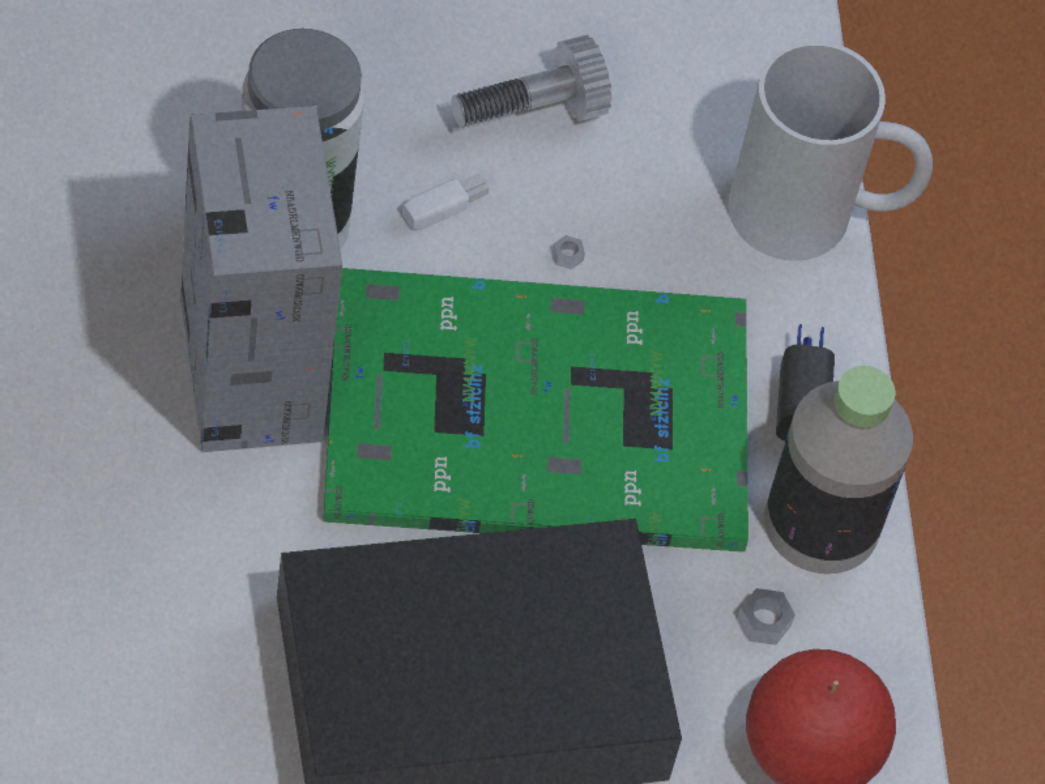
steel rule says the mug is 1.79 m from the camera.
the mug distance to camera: 1.79 m
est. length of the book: 0.19 m
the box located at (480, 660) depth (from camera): 1.67 m
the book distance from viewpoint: 1.78 m
